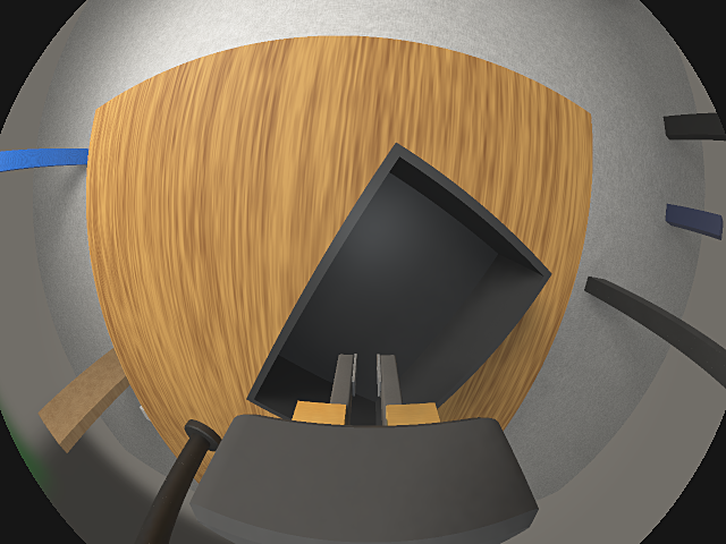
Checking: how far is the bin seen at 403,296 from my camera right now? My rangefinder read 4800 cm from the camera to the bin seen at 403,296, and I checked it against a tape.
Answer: It looks closer to 25 cm, so I'd double-check that 4800 cm.
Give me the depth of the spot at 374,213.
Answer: Around 22.6 cm.
